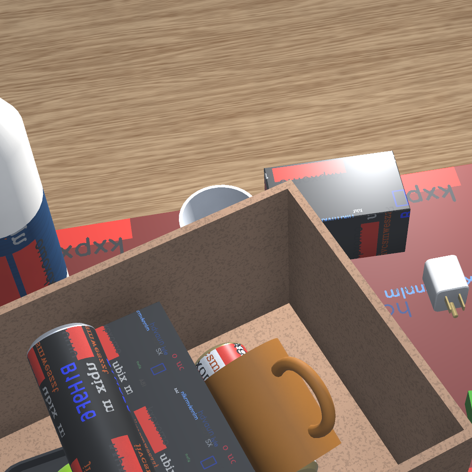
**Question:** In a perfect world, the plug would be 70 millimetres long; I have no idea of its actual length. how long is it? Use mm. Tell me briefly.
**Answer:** Probably 57 millimetres.

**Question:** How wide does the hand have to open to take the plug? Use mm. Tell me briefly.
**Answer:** 37 millimetres wide.

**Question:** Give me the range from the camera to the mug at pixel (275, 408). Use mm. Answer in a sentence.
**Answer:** That's 787 millimetres.

